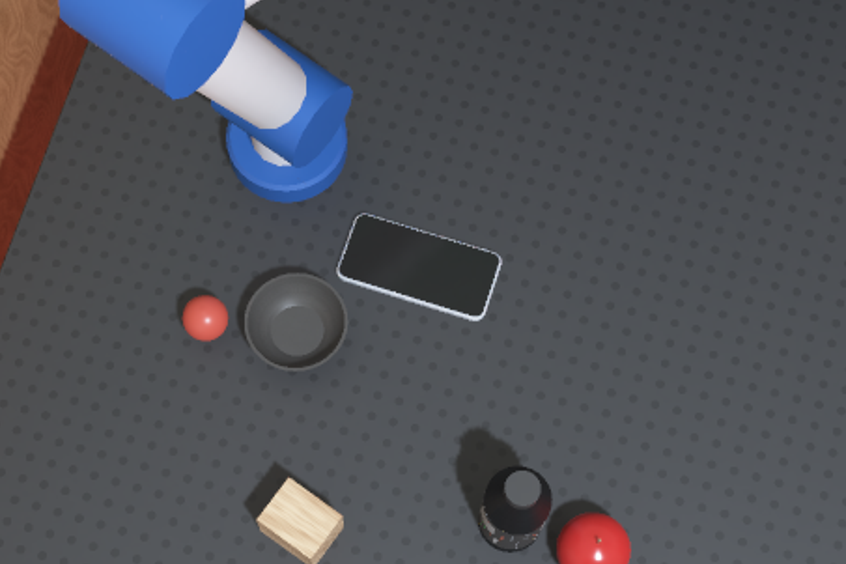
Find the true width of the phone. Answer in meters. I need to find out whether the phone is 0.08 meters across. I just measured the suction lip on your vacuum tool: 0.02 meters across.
0.07
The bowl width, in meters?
0.09
